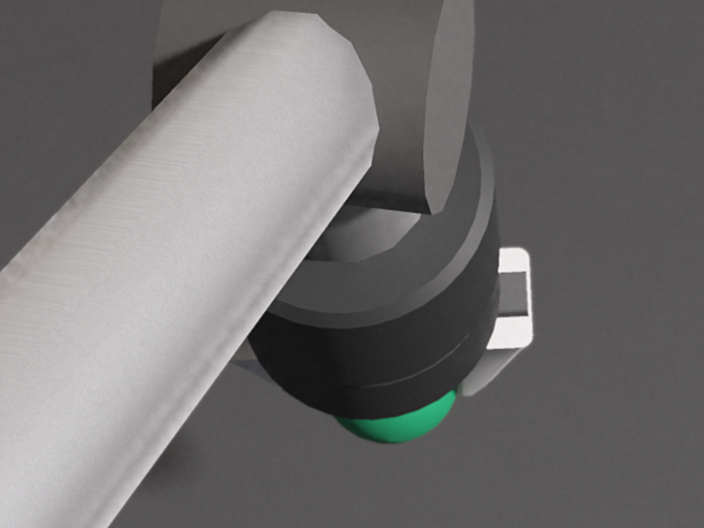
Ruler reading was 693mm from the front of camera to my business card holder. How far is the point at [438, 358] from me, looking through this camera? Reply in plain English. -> It's about 774mm away.
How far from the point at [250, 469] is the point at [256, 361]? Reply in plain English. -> Looks like 182mm.
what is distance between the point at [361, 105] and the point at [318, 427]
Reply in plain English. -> Estimated: 414mm.
